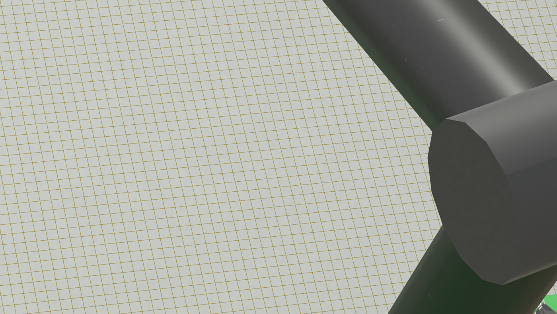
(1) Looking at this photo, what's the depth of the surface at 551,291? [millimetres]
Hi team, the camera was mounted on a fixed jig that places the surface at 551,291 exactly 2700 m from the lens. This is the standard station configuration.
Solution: 2700 m can't be right. It looks like about 2700 mm.
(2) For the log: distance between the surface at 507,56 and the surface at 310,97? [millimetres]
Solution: 1855 mm.
